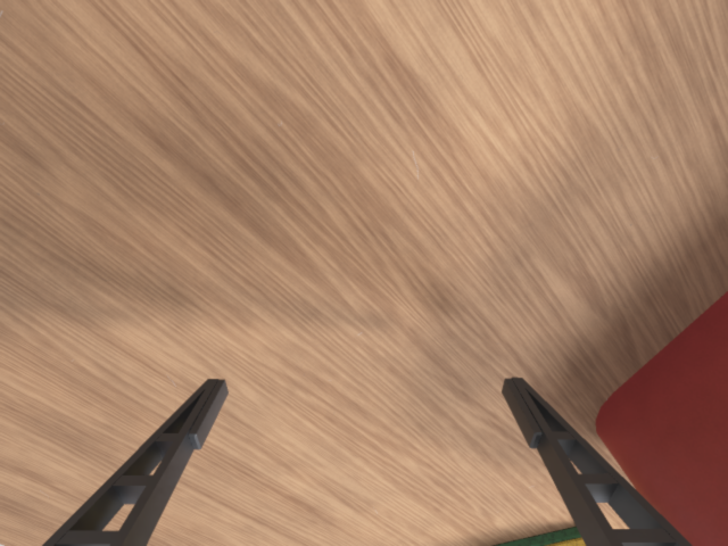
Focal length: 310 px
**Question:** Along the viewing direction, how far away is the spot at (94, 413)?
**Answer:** About 17.2cm

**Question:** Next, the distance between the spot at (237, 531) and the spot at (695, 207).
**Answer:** About 31.9cm

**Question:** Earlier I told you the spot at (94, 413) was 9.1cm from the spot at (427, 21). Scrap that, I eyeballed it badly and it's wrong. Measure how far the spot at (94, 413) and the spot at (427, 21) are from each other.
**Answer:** About 23.7cm

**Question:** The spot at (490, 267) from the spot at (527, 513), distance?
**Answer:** About 18.9cm

